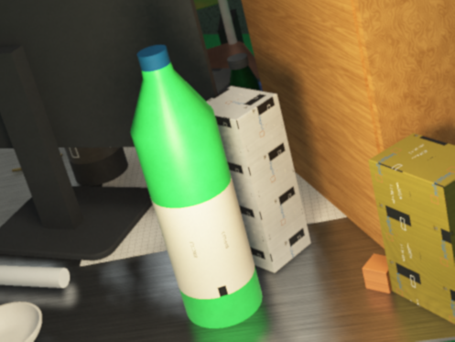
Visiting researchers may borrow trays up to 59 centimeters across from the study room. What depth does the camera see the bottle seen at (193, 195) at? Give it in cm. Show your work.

Real size ≈ 31.7 cm
Edge pixels: (148, 46), (234, 324)
Size in pixels = √((234 - 148)² + (324 - 46)²) = 291 px
Focal length ≈ 830 px
Distance from the camera = focal length × real size / size in pixels = 830 × 31.7 / 291 = 90.4 cm
